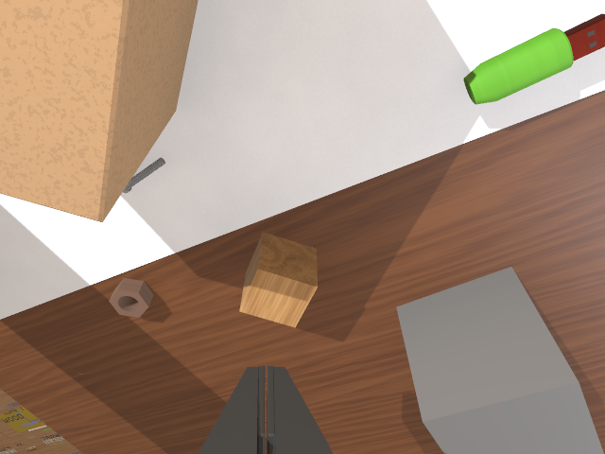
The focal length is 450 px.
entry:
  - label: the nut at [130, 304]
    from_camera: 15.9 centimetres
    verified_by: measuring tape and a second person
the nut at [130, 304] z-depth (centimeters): 15.9
